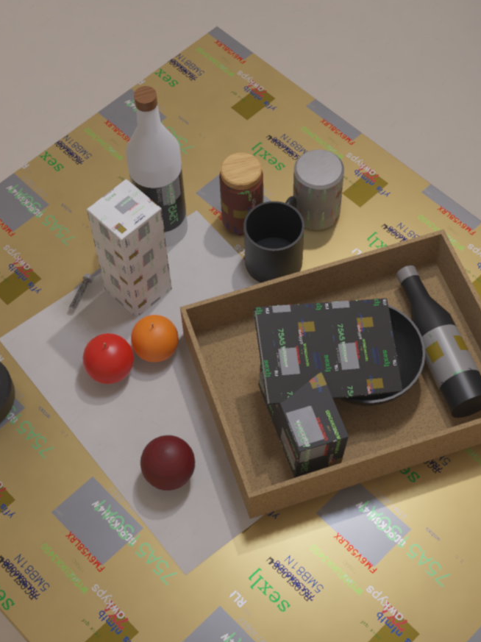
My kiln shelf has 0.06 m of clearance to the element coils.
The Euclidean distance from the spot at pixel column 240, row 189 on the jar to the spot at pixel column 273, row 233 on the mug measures 0.11 m.
